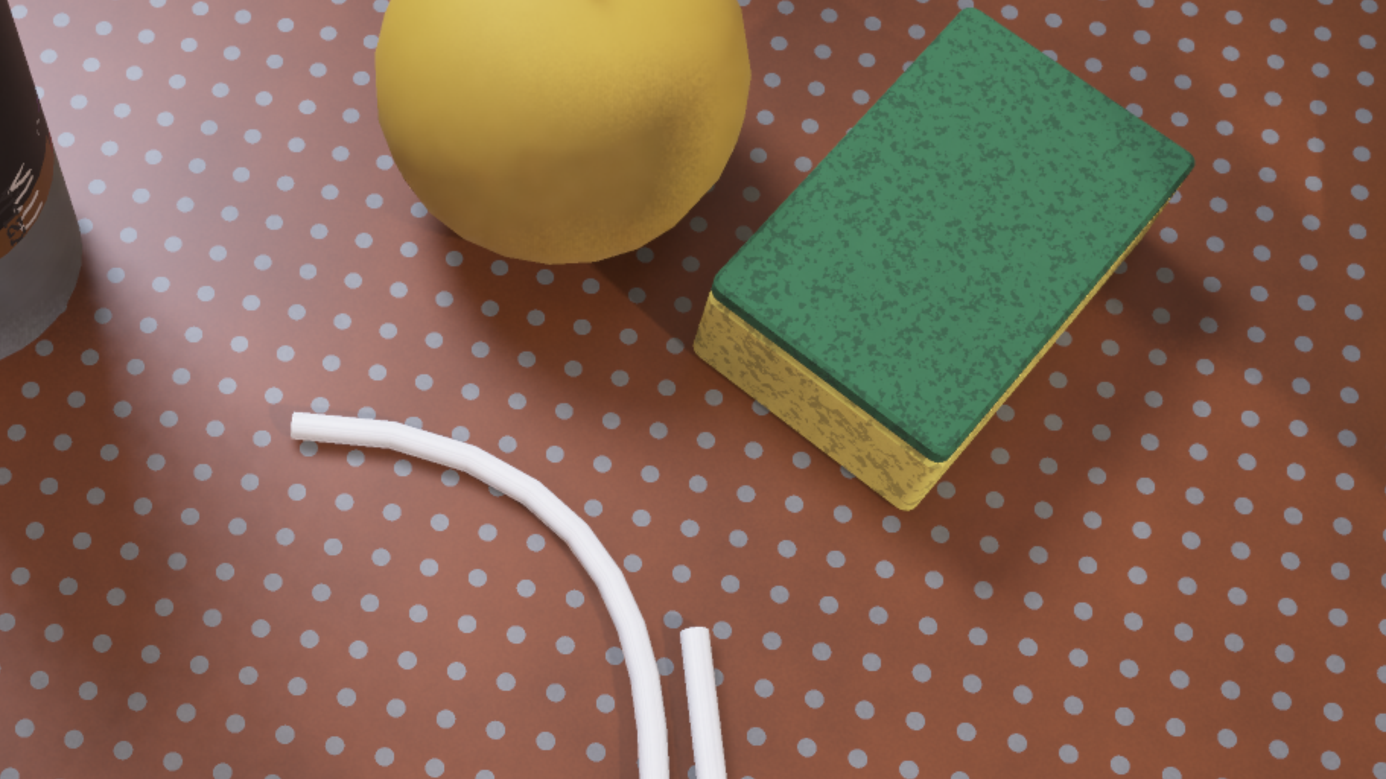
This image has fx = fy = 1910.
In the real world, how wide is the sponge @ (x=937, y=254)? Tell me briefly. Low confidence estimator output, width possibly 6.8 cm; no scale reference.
Around 6.4 cm, I'd say.
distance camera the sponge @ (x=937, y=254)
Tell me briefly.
Maybe 41.7 cm.
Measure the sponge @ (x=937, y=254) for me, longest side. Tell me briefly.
Around 10.3 cm long.
